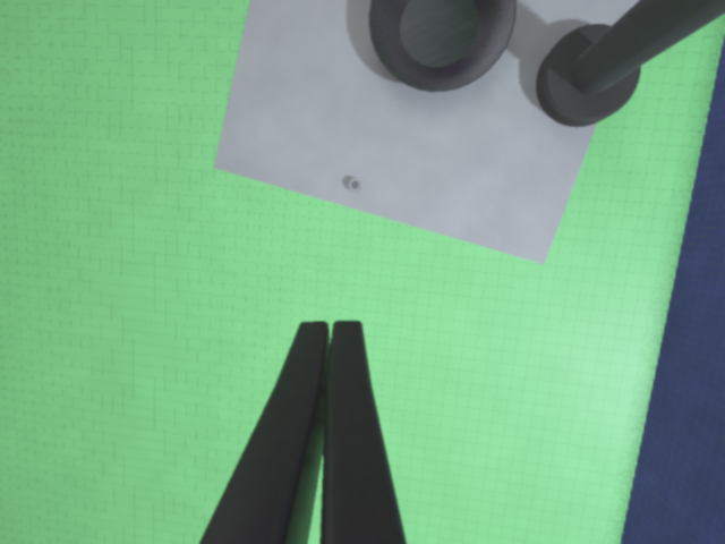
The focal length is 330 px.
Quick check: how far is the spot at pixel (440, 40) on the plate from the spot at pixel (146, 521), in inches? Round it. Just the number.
28
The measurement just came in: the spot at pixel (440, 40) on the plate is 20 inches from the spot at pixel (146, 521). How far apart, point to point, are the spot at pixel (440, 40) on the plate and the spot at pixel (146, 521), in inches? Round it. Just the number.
20
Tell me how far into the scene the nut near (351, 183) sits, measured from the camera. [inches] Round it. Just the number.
11
